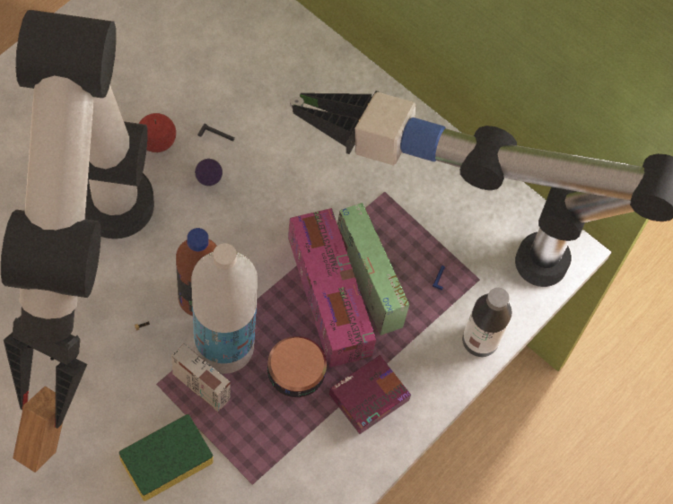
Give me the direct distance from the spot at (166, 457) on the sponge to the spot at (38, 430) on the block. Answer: About 0.26 metres.
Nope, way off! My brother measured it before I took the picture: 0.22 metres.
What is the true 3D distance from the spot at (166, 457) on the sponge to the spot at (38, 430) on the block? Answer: From what you told me, 0.22 metres.
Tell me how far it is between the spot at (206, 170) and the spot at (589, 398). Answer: I get 0.83 metres.
